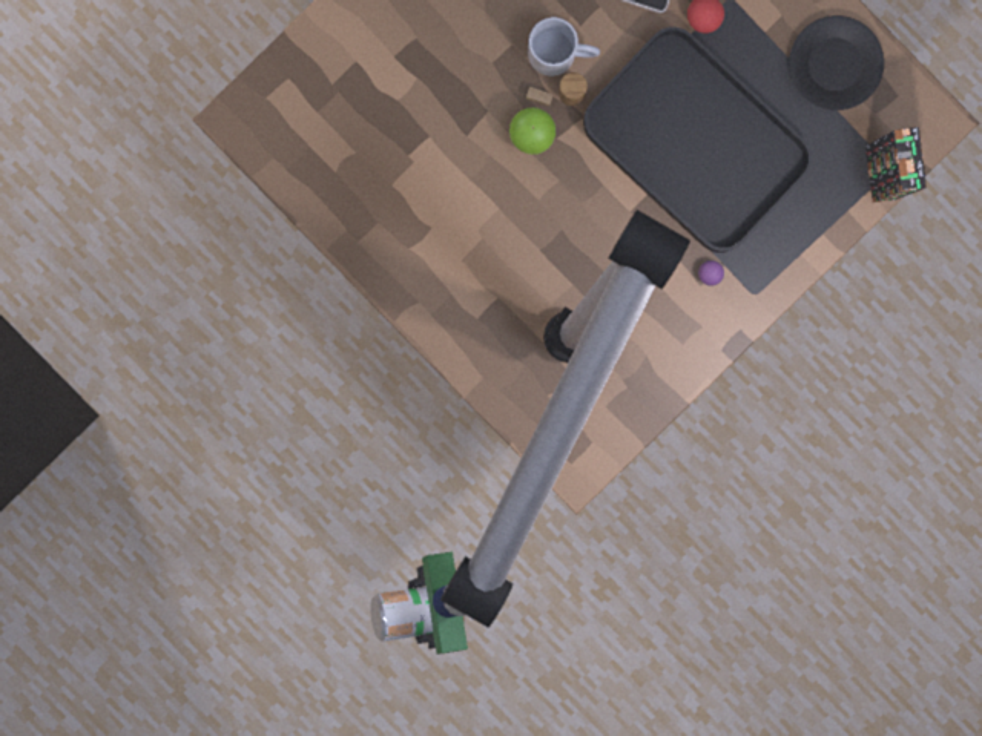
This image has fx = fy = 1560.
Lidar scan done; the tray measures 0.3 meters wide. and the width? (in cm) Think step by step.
Real span = 30.0 cm (as stated)
No estimate is needed, so the answer is 30.0 cm.
